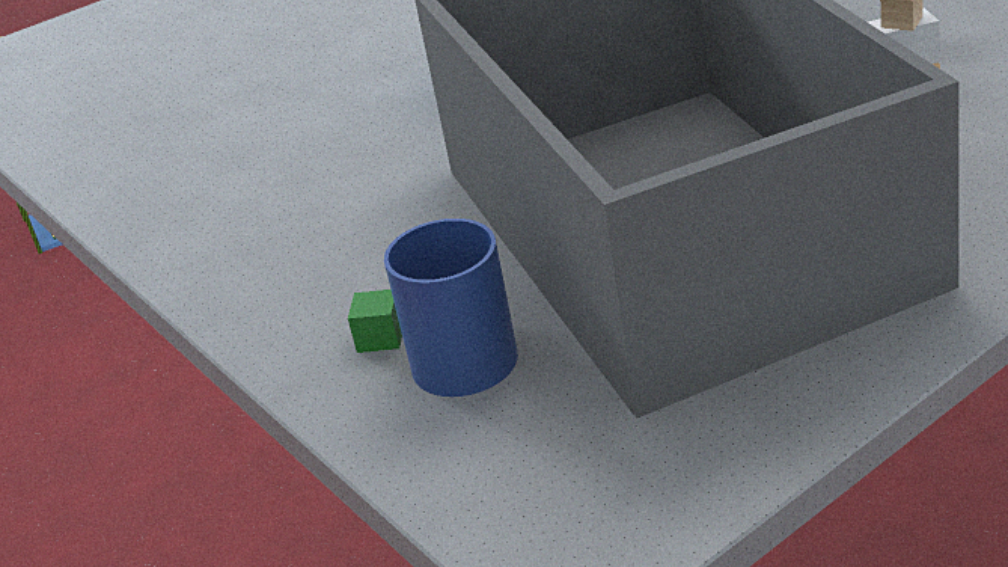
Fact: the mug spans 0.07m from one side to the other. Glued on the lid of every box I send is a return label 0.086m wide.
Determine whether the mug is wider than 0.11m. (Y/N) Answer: N
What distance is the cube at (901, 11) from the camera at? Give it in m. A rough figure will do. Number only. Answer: 1.23
